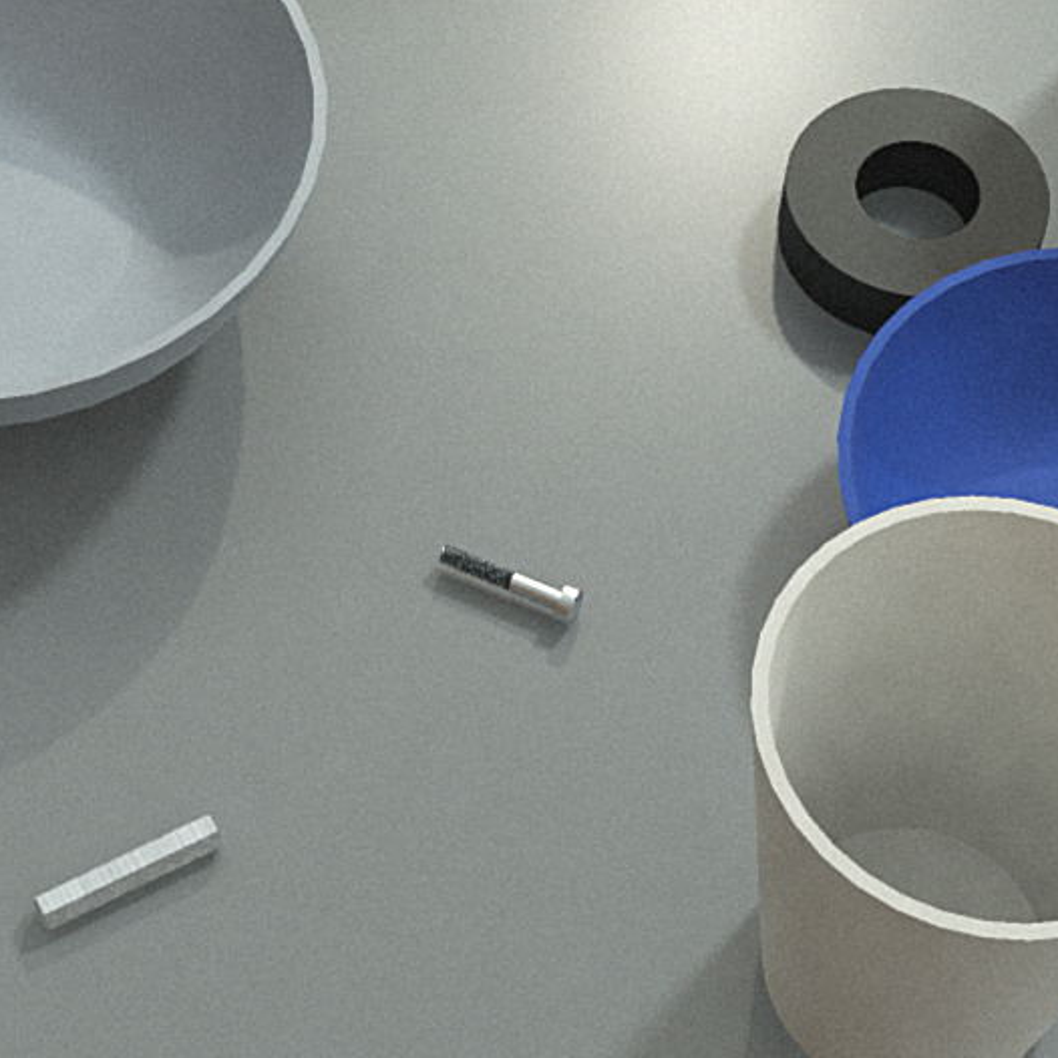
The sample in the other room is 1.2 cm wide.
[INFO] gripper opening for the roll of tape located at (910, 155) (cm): 7
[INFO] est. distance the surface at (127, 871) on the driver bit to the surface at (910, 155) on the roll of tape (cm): 27
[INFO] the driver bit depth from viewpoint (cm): 59.6
